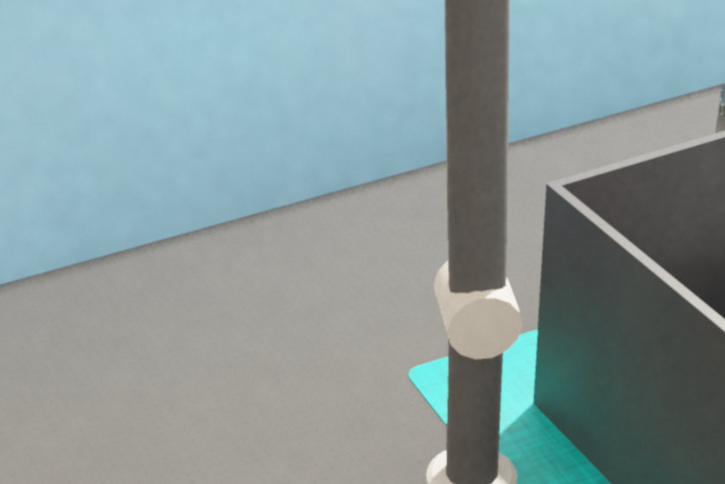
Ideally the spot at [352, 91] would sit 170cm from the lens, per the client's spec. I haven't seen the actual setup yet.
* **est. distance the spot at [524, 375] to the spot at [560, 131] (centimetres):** 44.9
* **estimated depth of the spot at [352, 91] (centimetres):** 154.9
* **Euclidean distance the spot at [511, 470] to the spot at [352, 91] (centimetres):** 51.3
